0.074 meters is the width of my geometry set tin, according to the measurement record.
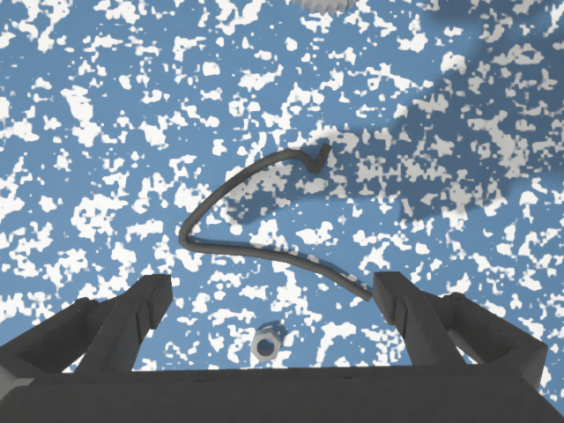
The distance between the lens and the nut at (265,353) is 0.198 meters.
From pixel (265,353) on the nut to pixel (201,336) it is 0.04 meters.
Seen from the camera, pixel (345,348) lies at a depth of 0.205 meters.
